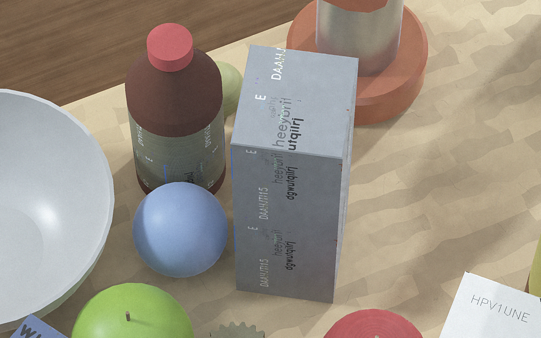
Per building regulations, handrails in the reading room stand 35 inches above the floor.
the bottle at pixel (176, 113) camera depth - 44.6 inches
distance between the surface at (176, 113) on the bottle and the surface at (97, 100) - 6.4 inches
